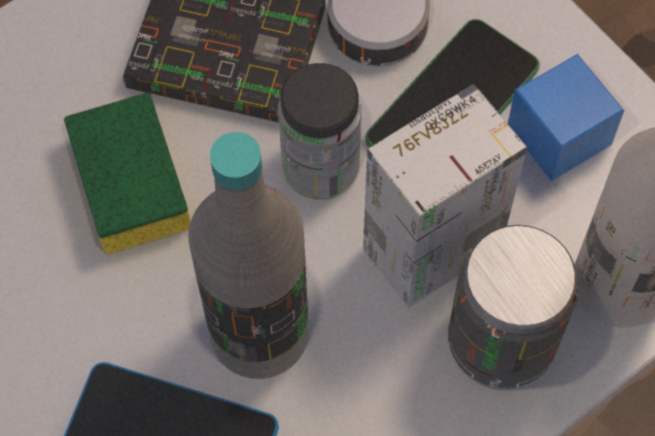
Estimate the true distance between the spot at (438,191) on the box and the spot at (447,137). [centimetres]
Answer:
about 4.2 cm
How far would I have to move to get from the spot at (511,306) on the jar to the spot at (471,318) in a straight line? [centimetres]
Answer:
about 3.2 cm
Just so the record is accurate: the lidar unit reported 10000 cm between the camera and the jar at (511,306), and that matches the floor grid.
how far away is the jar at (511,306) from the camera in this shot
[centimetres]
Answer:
It looks closer to 100.8 cm, so I'd double-check that 10000 cm.
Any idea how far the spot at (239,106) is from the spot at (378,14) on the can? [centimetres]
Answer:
about 13.8 cm
